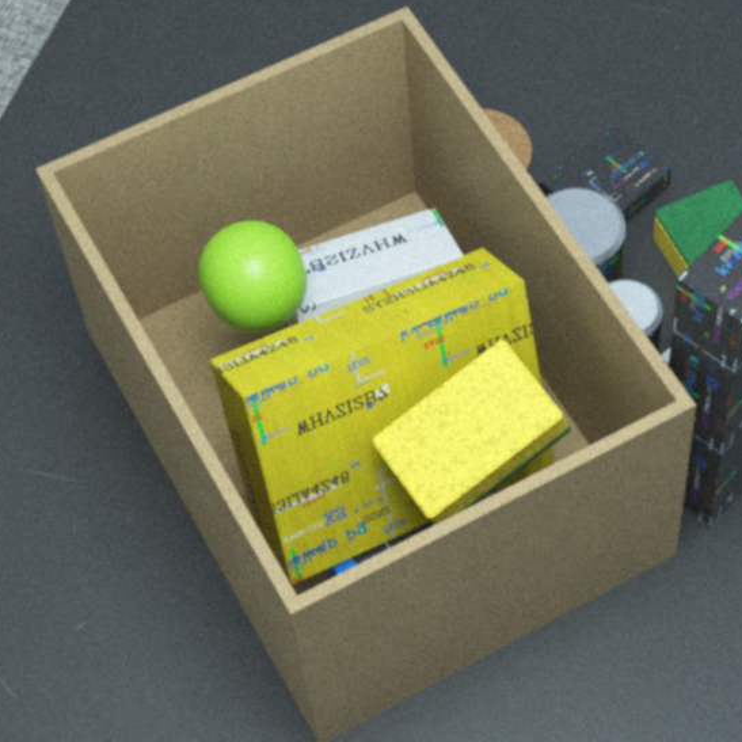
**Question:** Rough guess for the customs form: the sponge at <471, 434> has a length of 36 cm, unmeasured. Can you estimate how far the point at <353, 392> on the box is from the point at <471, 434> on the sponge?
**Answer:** 9 cm

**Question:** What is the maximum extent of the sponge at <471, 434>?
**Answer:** 11 cm

